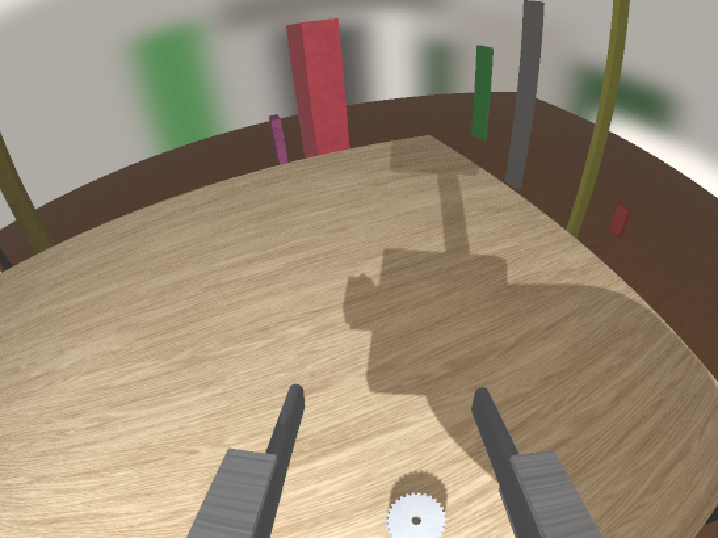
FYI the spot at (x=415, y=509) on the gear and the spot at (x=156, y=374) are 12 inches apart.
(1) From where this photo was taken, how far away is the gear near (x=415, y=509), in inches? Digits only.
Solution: 8.1
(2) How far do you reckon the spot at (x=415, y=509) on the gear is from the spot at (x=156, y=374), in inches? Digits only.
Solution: 12
